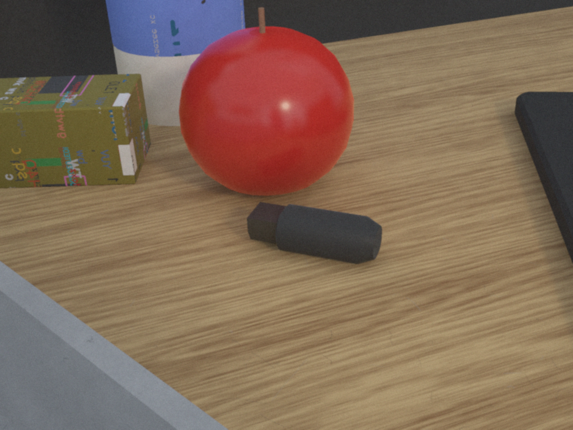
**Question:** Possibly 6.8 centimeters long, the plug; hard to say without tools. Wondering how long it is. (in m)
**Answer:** 0.054 m or so.

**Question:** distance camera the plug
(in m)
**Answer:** Close to 0.274 m.

